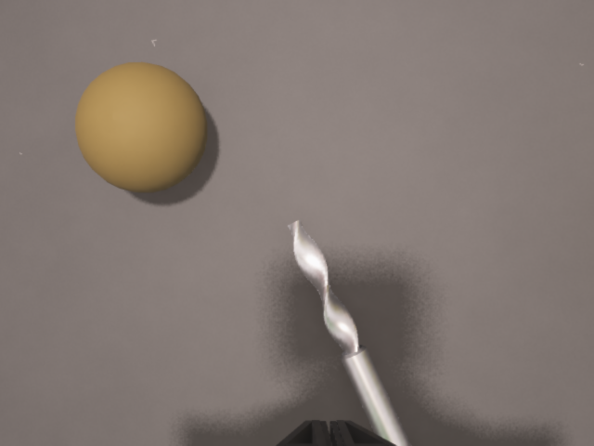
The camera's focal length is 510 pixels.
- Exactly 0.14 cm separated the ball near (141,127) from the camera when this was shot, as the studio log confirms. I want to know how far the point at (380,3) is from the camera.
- approx. 0.171 m
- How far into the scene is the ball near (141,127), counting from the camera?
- I think there's been a mix-up: it looks like 0.138 m, not 0.14 cm.
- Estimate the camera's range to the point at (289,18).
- approx. 0.173 m
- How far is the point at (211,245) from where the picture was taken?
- approx. 0.176 m
